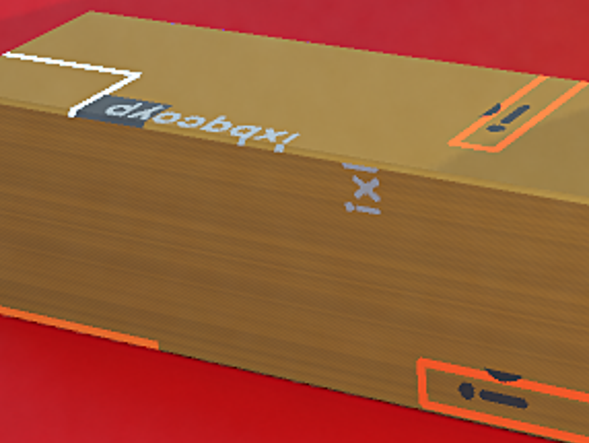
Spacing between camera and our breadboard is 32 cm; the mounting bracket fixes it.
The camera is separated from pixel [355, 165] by 32 cm.
